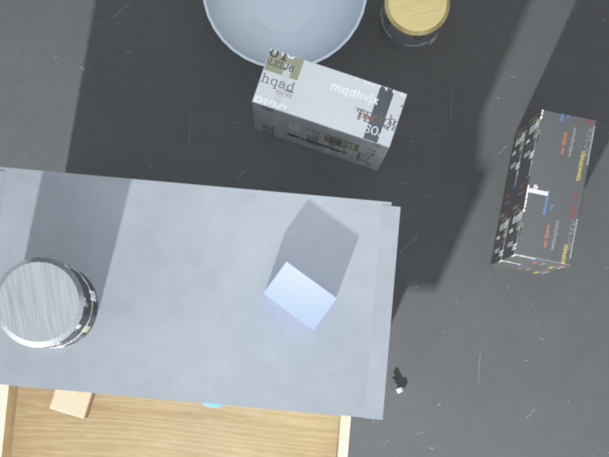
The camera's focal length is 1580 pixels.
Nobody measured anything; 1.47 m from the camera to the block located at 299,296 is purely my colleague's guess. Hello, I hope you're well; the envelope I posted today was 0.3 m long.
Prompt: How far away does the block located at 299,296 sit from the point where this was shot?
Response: 1.39 m

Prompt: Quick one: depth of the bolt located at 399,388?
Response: 1.86 m

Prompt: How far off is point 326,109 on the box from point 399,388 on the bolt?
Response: 0.37 m

